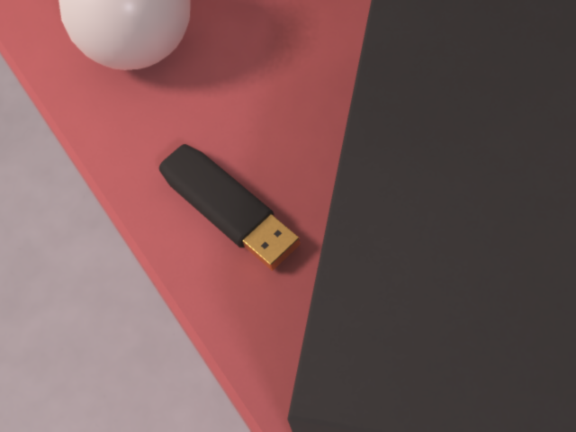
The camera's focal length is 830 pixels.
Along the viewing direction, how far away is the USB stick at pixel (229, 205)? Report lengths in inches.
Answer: ~9.7in.
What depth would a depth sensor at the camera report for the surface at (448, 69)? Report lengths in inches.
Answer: ~7.8in.
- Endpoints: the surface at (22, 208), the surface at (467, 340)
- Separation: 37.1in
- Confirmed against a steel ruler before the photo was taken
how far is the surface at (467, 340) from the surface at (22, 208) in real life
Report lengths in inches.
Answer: 37.1in.
